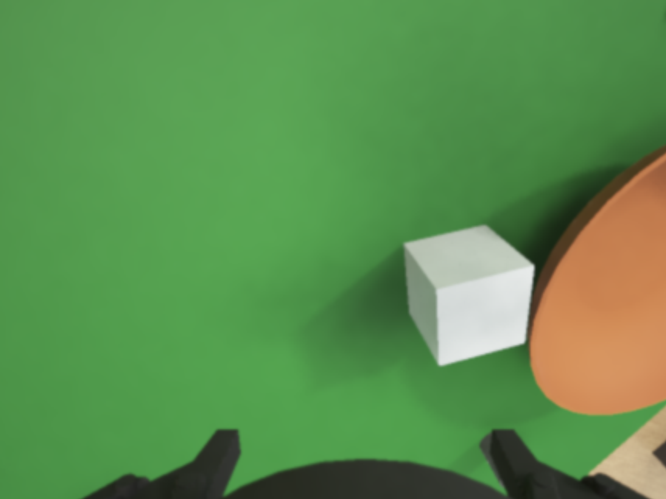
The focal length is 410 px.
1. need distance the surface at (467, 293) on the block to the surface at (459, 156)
Roughly 7 cm in a straight line.
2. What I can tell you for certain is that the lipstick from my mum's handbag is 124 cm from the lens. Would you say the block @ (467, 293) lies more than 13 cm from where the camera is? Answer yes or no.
yes
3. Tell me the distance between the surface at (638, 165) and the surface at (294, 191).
About 15 cm.
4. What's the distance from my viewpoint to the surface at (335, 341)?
Maybe 24 cm.
